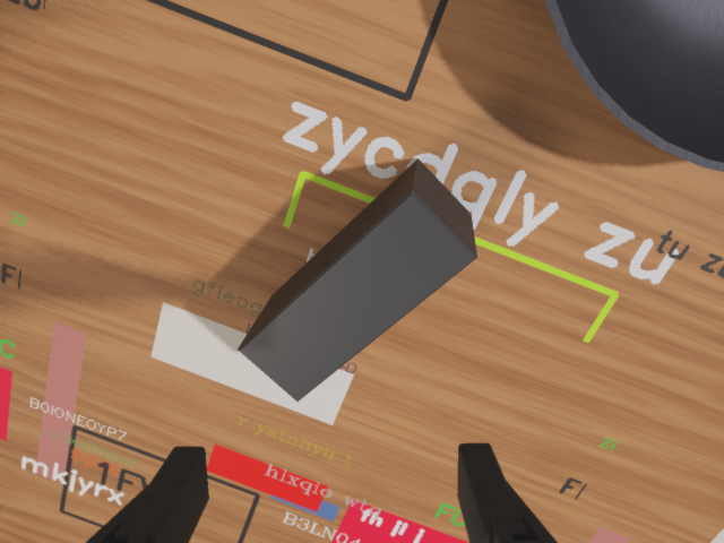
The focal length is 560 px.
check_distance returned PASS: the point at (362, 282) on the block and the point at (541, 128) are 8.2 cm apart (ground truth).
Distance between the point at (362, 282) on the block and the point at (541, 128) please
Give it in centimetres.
8.2
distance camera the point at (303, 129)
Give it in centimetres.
20.2
